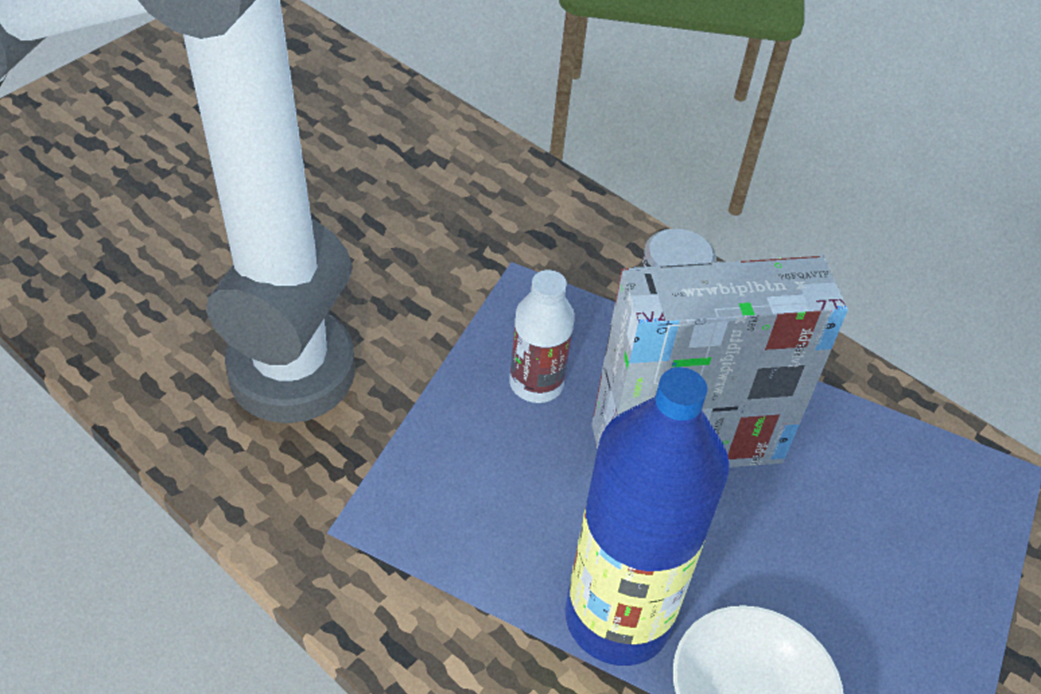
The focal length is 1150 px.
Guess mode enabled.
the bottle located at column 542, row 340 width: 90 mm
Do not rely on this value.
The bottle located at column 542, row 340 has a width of 49 mm.
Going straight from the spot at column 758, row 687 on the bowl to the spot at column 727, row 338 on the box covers 276 mm.
